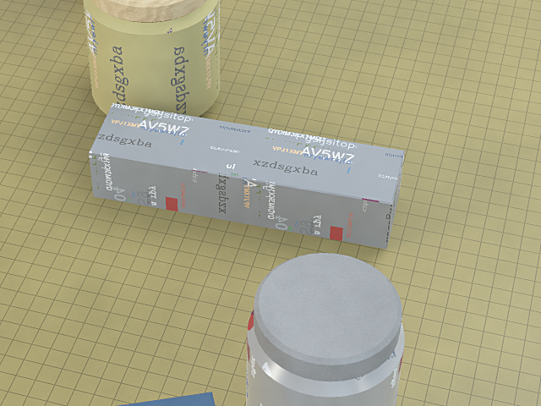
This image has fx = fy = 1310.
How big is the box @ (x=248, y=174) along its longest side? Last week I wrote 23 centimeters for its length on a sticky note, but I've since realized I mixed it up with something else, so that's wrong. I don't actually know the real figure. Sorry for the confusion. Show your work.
Distance ≈ 76.8 cm
Edges: (92, 145), (397, 200)
Size in the image = √((397 - 92)² + (200 - 145)²) = 310 px
Real size = distance · size in the image / focal length = 76.8 · 310 / 1310 = 18.2 cm
